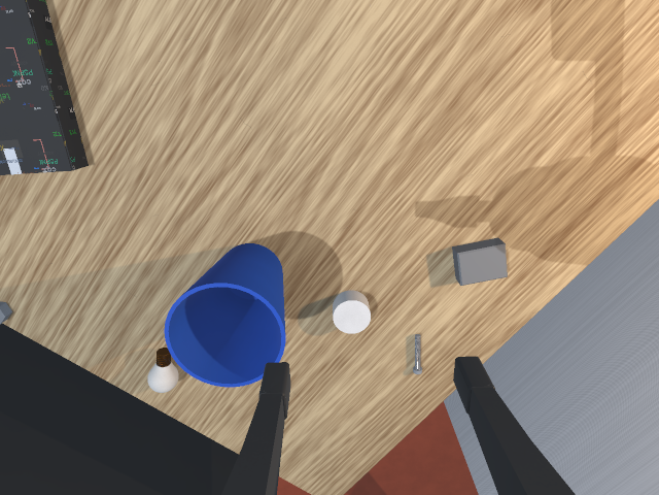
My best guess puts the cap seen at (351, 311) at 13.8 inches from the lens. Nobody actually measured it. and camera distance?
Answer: approx. 15.7 inches
